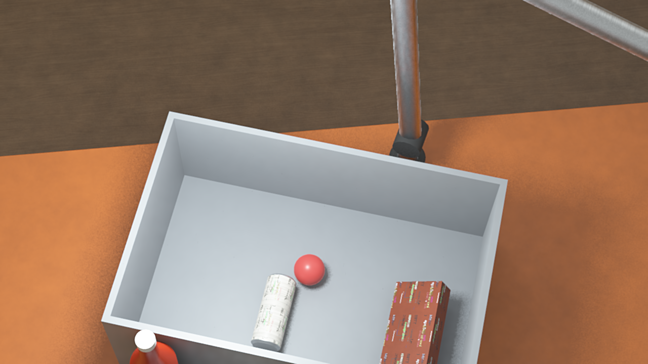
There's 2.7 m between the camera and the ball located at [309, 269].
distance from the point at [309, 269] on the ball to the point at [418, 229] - 0.3 m.
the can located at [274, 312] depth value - 2.7 m.
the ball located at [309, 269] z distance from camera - 2.7 m.
